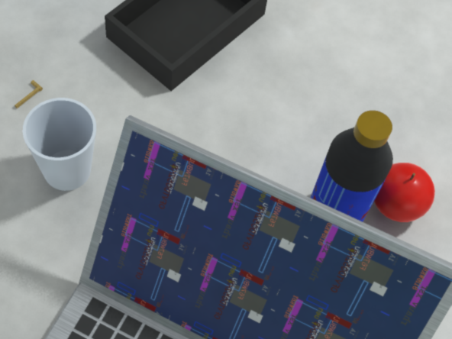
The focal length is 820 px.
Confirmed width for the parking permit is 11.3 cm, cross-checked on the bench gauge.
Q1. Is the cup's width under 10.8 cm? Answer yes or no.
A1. yes

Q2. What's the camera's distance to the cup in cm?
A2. Roughly 85.1 cm from the viewpoint.

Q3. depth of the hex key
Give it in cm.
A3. It's 89.9 cm away.

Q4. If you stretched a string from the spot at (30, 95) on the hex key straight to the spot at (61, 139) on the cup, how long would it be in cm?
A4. The distance is about 8.1 cm.

